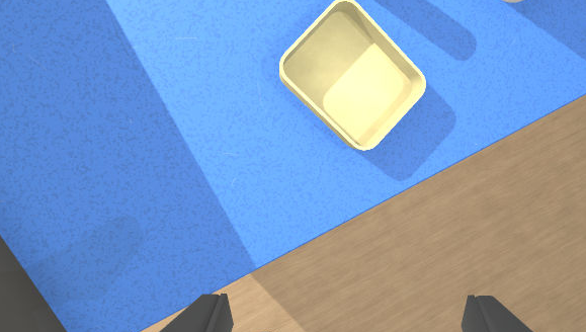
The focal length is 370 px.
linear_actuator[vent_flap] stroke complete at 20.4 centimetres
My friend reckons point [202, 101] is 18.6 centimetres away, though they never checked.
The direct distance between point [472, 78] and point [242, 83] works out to 24 centimetres.
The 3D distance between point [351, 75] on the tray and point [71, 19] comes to 25.4 centimetres.
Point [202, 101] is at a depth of 37 centimetres.
